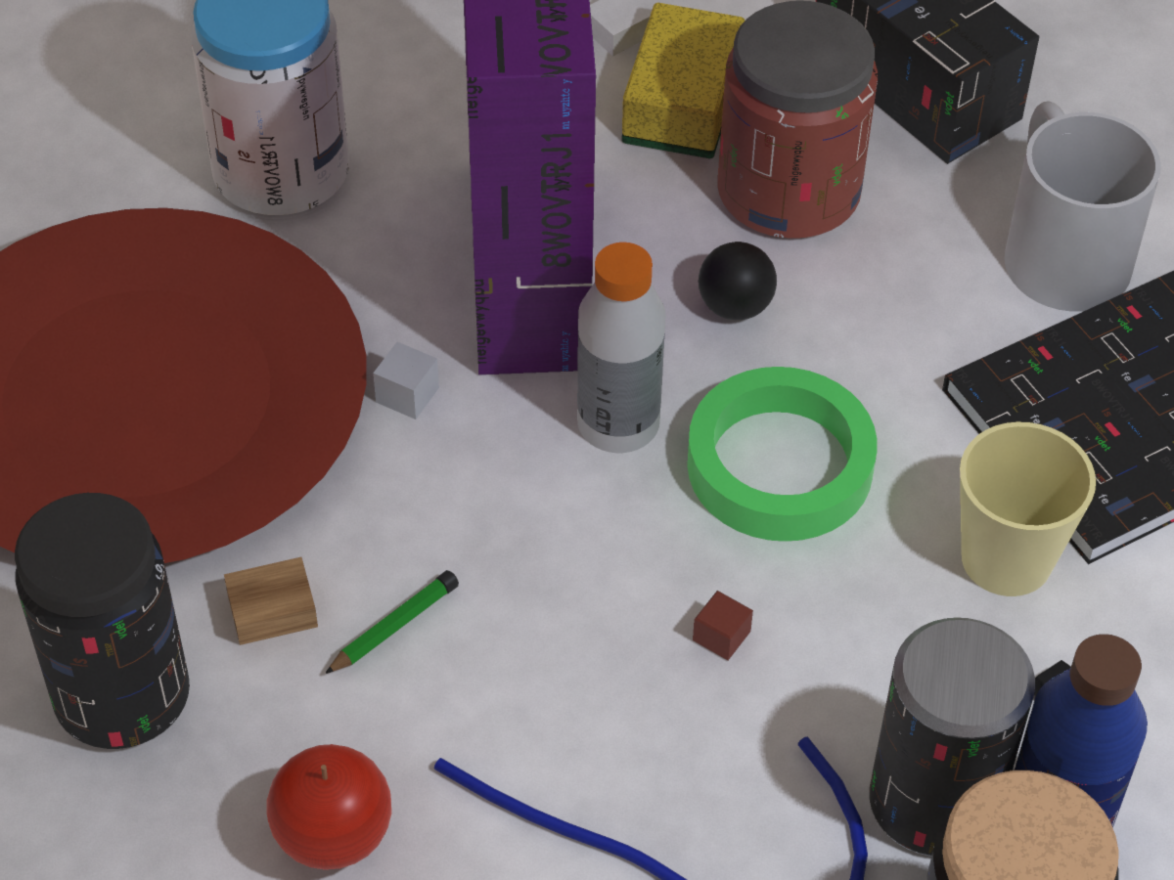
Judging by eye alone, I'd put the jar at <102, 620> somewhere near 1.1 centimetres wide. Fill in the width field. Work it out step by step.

Depth ≈ 120.0 cm
Opposite edges: (32, 640), (171, 600)
Size in pixels = √((171 - 32)² + (640 - 600)²) = 145 px
Focal length ≈ 2480 px
True size = depth · size in pixels / focal length = 120.0 · 145 / 2480 = 7.0 cm
